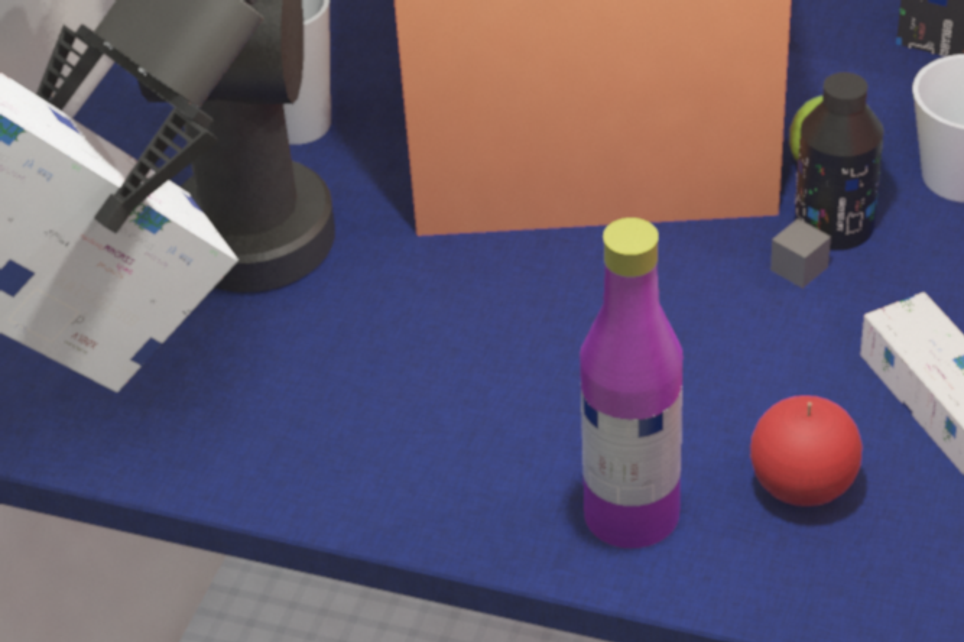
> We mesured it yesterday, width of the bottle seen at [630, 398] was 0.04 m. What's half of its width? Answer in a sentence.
That comes to 0.02 m.
